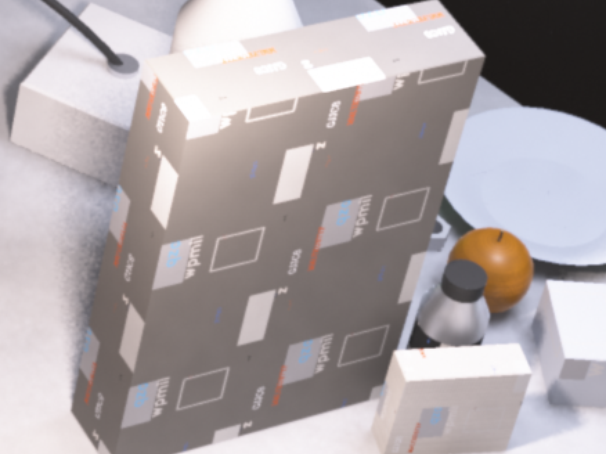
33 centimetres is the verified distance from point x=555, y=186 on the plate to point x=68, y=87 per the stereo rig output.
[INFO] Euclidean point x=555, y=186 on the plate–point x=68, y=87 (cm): 33
